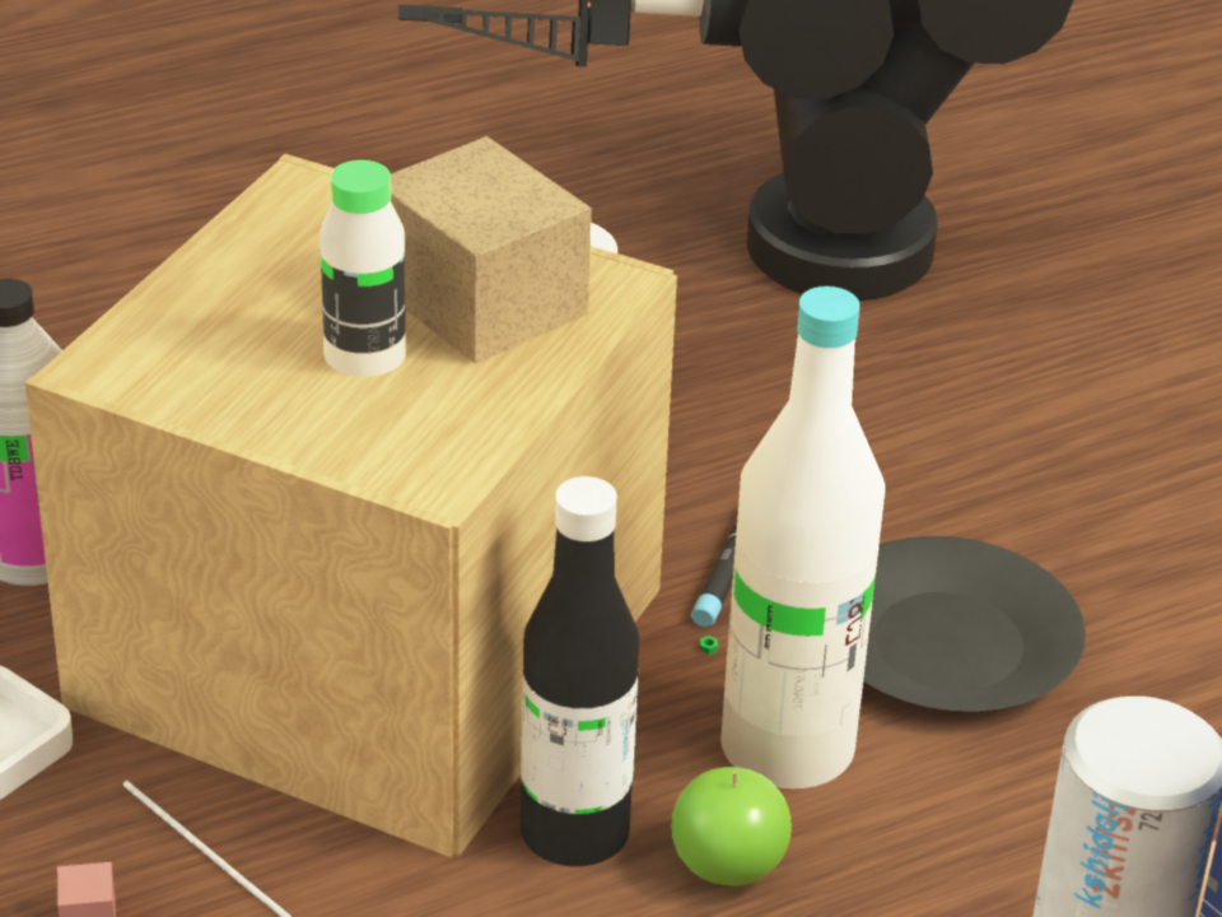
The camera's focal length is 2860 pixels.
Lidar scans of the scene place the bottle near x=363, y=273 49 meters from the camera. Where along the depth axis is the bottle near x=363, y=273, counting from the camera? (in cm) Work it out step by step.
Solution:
49 meters can't be right, so I'll go by the picture.
True size ≈ 4.2 cm
Edges: (321, 270), (403, 267)
Size in pixels = √((403 − 321)² + (270 − 267)²) = 82 px
Depth = focal length × true size / size in pixels = 2860 × 4.2 / 82 = 146.5 cm
